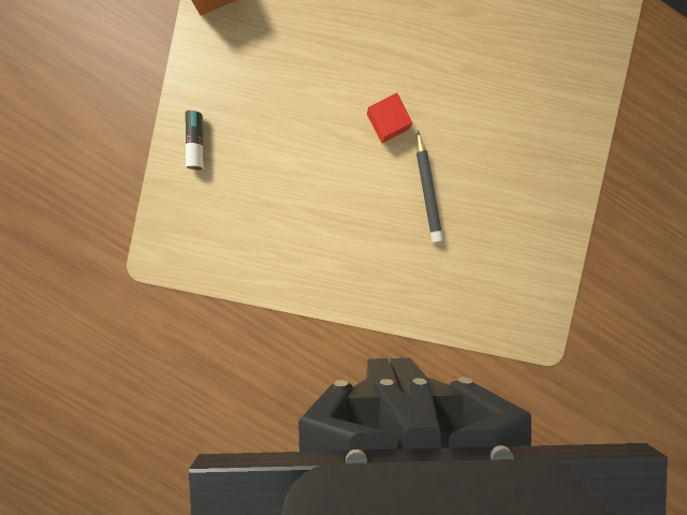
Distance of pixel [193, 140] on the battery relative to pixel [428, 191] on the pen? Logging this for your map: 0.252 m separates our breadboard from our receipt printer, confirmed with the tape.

0.219 m or so.

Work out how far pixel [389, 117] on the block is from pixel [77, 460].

Roughly 0.437 m in a straight line.

